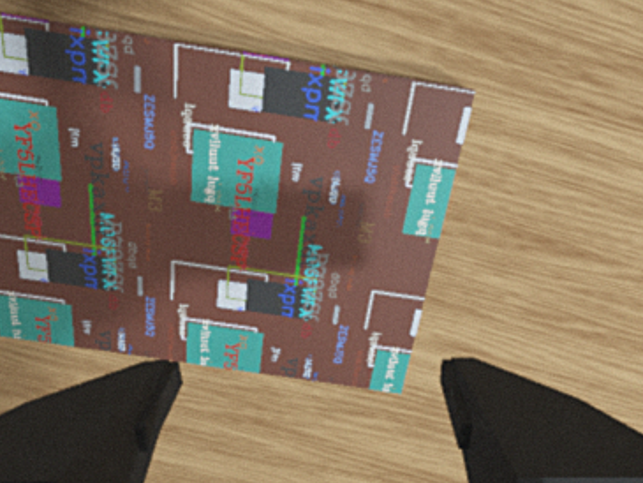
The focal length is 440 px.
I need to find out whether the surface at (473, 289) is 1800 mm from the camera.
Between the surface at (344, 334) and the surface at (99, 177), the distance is 135 mm.
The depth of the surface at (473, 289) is 226 mm.
